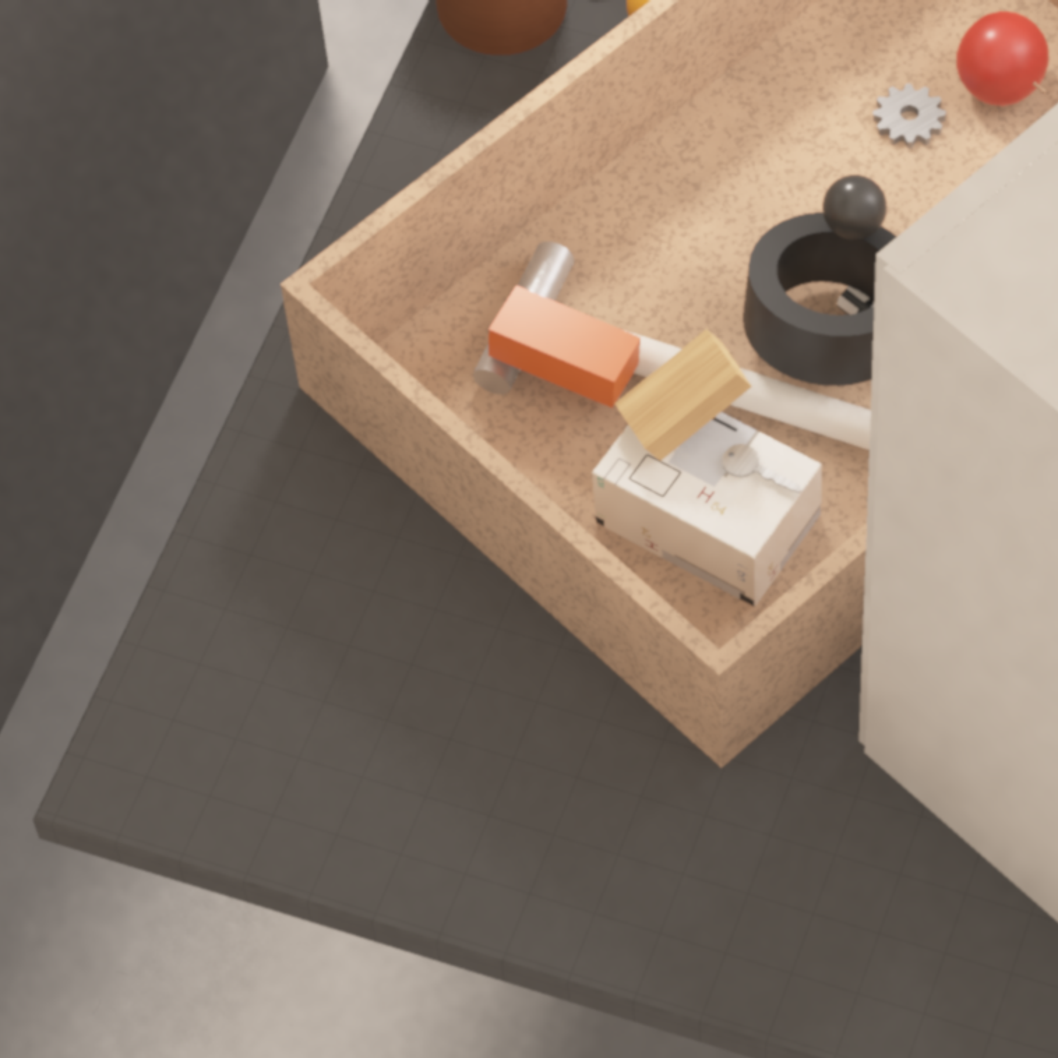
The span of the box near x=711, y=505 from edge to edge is 0.13 meters.
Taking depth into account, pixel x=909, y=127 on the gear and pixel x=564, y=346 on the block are 0.32 meters apart.
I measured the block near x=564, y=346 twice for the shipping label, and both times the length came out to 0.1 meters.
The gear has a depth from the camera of 2.89 meters.
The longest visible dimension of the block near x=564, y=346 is 0.1 meters.
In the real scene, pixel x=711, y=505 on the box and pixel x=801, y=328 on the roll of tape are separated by 0.14 meters, point to point.
